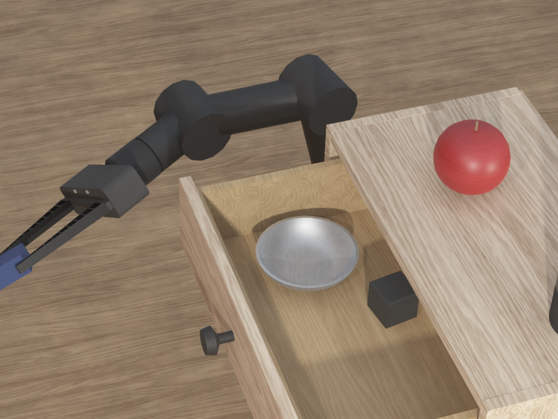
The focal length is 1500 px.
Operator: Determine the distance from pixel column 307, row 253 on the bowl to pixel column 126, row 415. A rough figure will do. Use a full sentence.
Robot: Taking depth into account, pixel column 307, row 253 on the bowl and pixel column 126, row 415 are 0.5 m apart.
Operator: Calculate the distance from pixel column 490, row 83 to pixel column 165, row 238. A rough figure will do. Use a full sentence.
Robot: The 3D distance between pixel column 490, row 83 and pixel column 165, row 238 comes to 0.6 m.
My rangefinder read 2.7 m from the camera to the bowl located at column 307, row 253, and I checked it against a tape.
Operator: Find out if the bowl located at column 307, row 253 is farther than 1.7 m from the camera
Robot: yep
